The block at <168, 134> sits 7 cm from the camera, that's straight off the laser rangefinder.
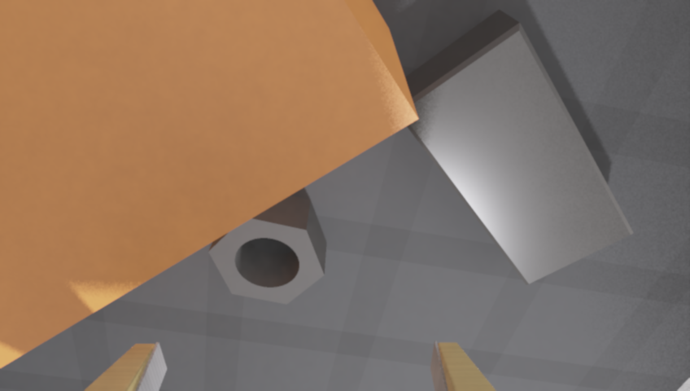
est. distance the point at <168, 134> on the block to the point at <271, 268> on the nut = 10 cm
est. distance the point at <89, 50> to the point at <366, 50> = 4 cm
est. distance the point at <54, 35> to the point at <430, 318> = 16 cm
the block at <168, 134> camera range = 7 cm
